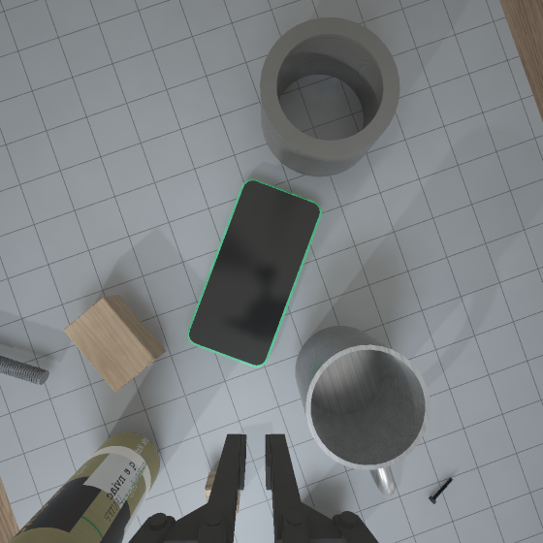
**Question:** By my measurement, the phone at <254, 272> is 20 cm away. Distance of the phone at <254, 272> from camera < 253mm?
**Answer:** Yes.

